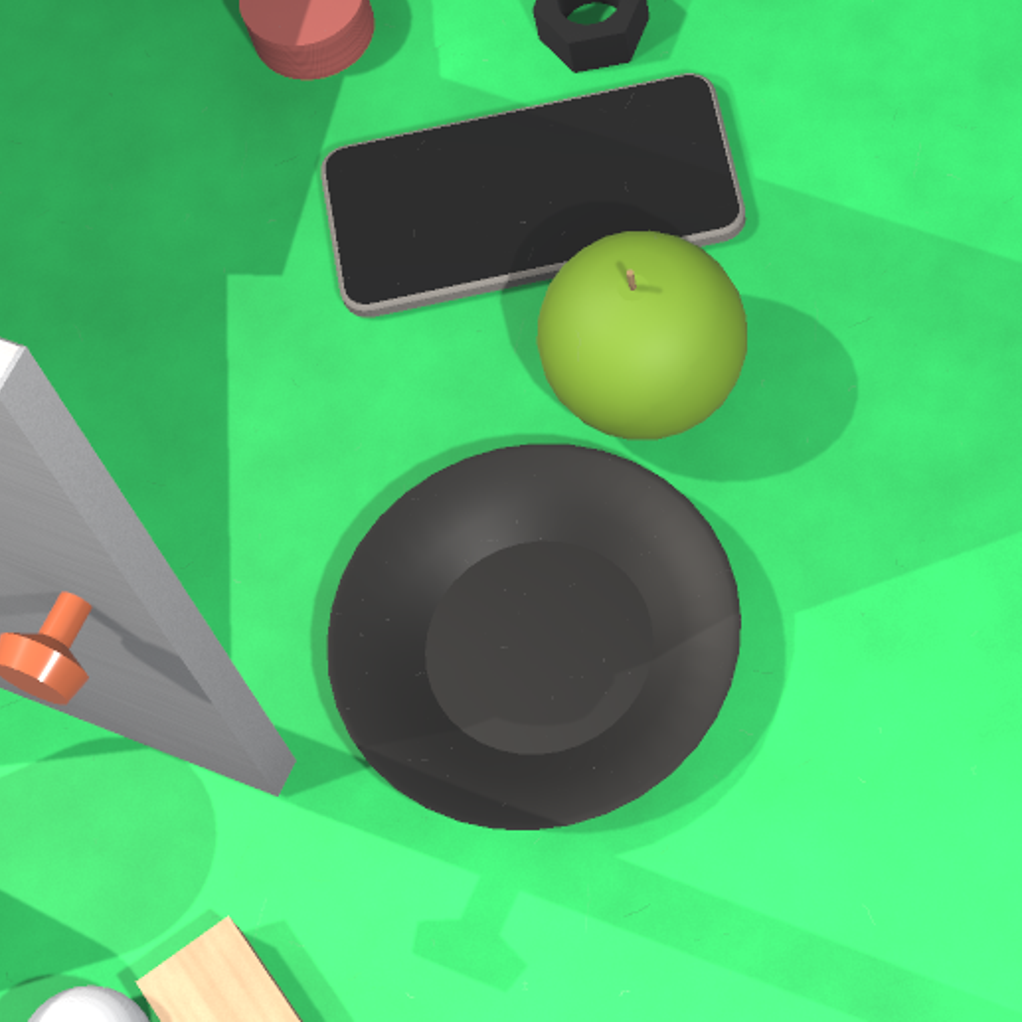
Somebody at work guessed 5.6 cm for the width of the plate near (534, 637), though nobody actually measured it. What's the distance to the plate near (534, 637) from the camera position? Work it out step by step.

Physical size ≈ 14.2 cm
Endpoints: (388, 782), (679, 491)
Size in the image = √((679 - 388)² + (782 - 491)²) = 412 px
Focal length ≈ 2570 px
Distance = focal length × physical size / size in the image = 2570 × 14.2 / 412 = 88.6 cm
